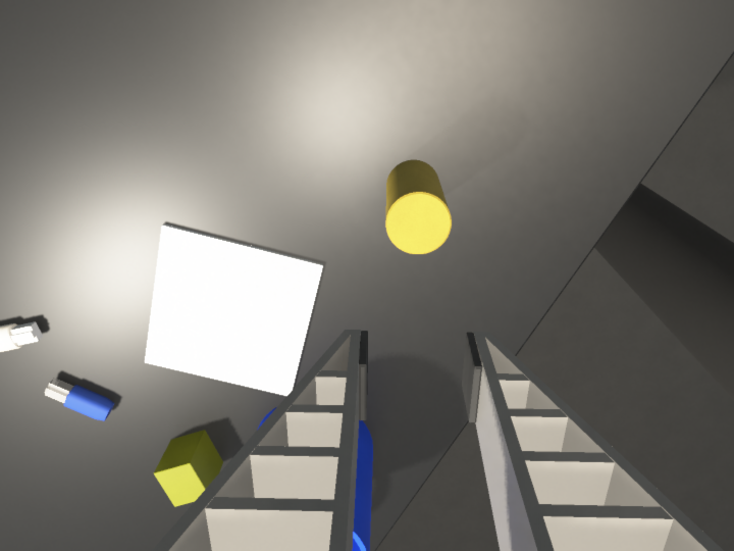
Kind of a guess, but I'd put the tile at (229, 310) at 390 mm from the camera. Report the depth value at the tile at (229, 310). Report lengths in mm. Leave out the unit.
389
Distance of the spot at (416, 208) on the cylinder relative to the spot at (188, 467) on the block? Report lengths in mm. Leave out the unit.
247
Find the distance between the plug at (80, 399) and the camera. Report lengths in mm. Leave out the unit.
409
